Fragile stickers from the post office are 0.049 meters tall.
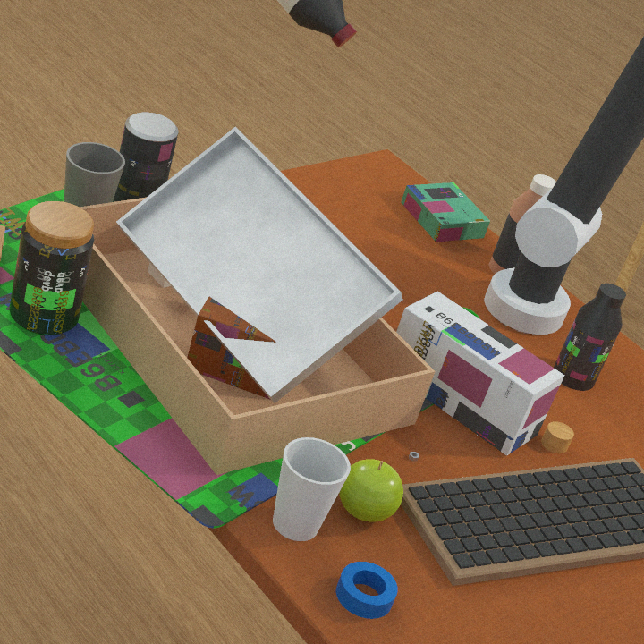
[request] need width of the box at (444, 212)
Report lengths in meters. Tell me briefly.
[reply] 0.1 meters wide.
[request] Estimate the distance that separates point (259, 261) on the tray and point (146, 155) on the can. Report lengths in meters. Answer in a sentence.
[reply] My estimate is 0.26 meters.
